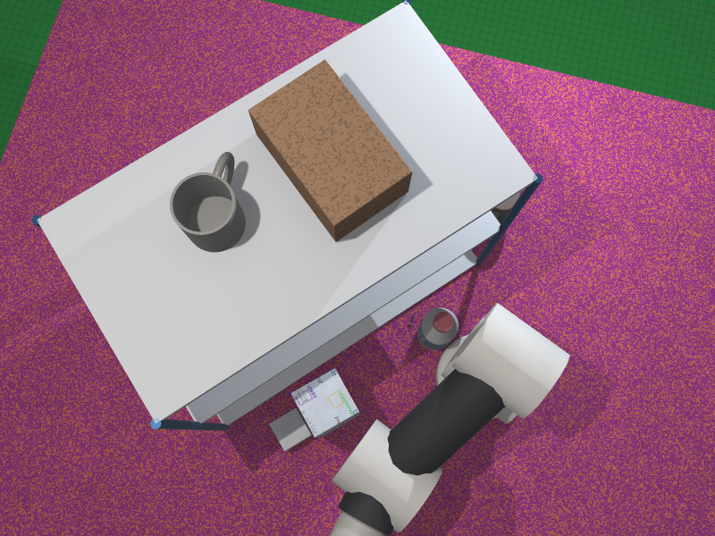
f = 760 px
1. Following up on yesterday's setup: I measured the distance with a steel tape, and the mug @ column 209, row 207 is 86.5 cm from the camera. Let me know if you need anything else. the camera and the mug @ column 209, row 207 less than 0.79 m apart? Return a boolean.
false
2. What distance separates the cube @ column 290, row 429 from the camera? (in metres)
1.202
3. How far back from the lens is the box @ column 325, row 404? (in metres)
1.058
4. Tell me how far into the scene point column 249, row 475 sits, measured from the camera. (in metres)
1.234
